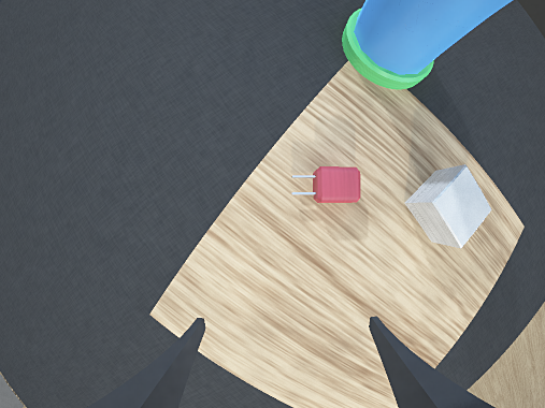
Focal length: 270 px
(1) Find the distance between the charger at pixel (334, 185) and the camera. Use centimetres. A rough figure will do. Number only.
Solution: 19
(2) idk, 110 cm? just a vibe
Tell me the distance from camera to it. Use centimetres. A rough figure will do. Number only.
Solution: 19
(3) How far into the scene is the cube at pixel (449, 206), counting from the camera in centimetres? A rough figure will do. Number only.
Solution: 17
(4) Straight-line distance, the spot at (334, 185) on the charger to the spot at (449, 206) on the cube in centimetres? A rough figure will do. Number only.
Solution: 9
